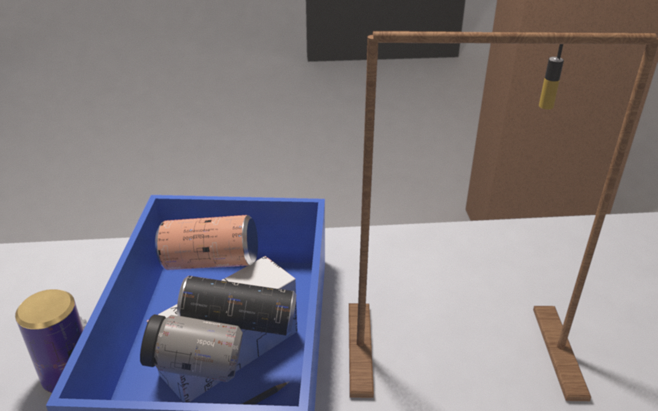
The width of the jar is 0.06 m.
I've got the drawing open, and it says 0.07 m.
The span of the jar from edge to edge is 0.07 m.
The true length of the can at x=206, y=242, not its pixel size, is 0.16 m.
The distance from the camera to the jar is 0.77 m.
